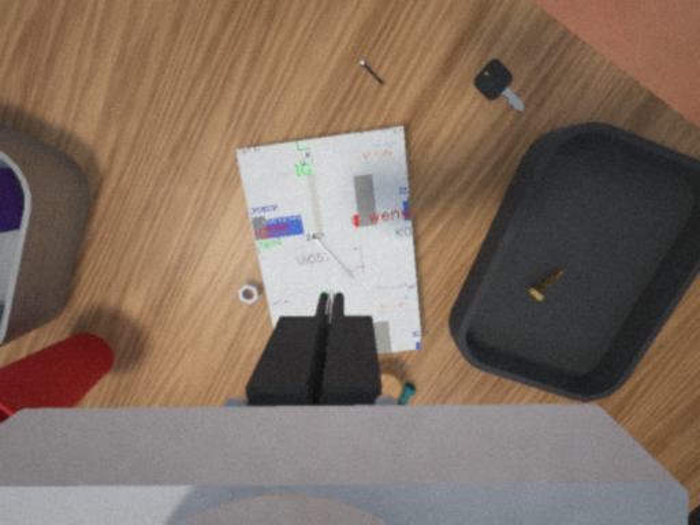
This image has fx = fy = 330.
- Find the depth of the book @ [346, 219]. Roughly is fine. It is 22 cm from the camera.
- The stated value is 22 cm.
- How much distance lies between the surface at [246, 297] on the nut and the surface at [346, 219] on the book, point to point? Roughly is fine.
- Straight line: 10 cm.
